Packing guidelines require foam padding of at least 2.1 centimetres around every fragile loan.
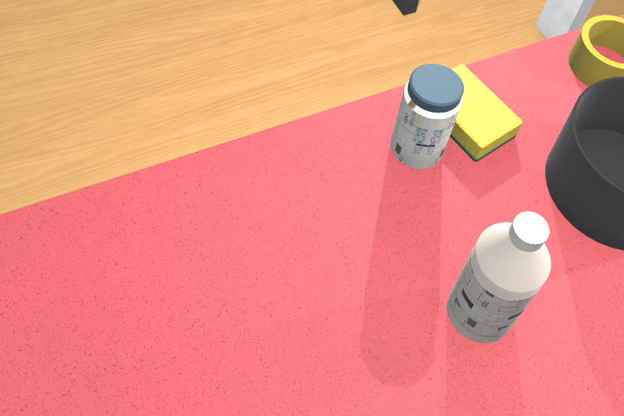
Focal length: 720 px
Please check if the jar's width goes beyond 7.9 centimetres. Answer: Nope
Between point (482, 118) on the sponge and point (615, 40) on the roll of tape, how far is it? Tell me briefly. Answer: Estimated: 26 centimetres.
